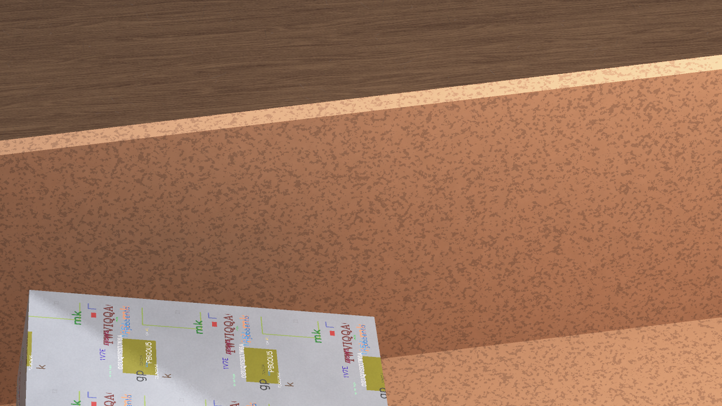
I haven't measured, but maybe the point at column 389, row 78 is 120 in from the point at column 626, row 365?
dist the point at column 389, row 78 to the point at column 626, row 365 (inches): 70.1
